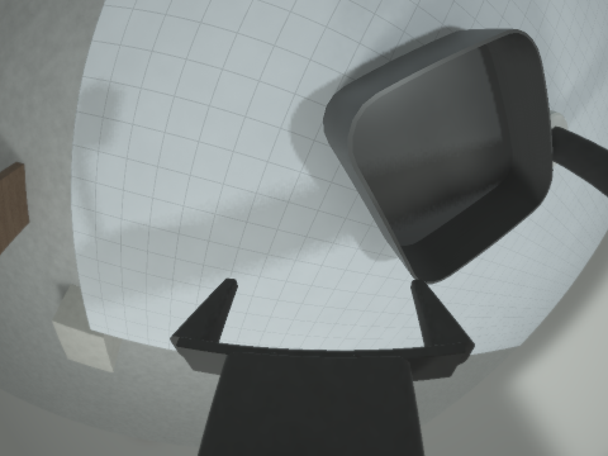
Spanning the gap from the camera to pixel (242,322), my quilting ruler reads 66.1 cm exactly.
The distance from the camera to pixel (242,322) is 66.1 cm.
